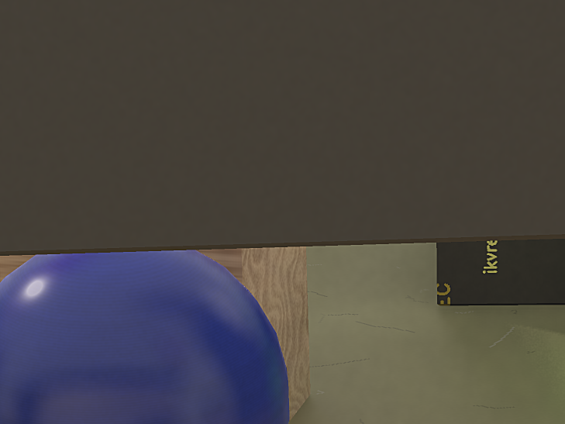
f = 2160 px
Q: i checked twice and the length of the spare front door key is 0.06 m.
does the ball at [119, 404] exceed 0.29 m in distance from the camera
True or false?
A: True
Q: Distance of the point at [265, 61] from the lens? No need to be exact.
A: 0.3 m
